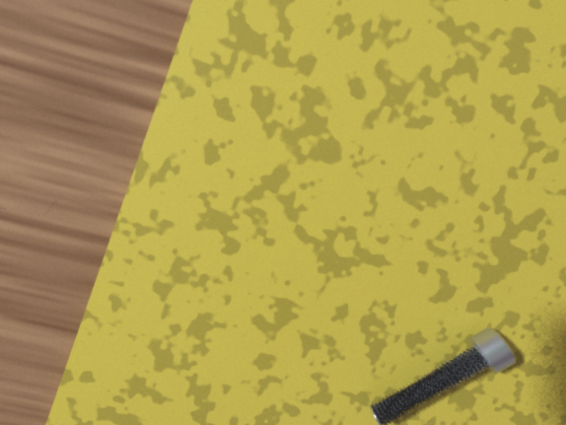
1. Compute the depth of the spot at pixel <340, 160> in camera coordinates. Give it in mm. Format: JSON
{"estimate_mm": 117}
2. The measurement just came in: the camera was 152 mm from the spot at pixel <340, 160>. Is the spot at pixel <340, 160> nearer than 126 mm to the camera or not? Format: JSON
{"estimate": false}
